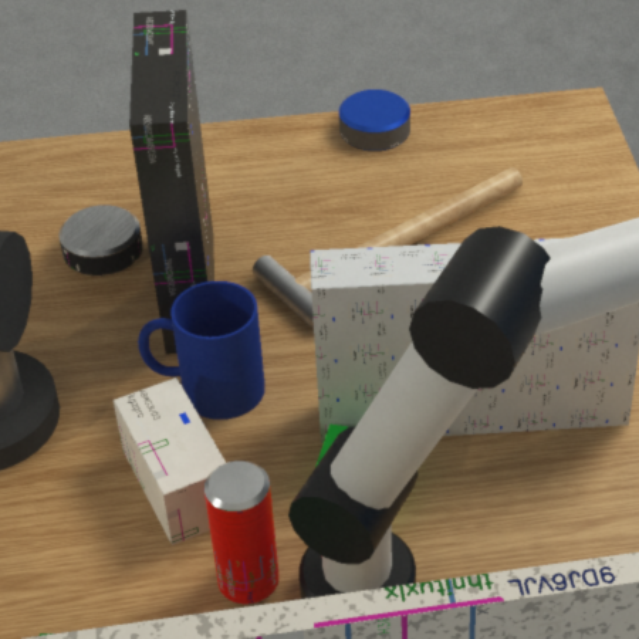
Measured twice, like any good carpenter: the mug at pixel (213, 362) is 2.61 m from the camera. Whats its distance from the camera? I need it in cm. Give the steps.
Depth = 261.0 cm (from the question)
Answer: 261.0 cm
